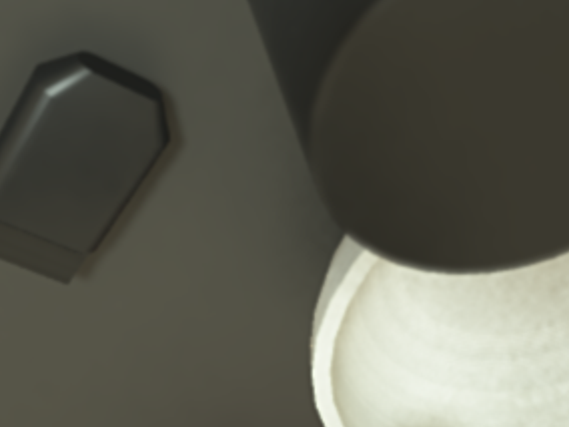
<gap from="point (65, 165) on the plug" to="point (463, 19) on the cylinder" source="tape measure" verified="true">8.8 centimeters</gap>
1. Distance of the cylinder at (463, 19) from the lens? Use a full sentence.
The camera is separated from the cylinder at (463, 19) by 8.5 centimeters.
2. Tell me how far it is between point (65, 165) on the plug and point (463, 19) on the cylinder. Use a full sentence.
As the crow flies, point (65, 165) on the plug to point (463, 19) on the cylinder is 8.8 centimeters.
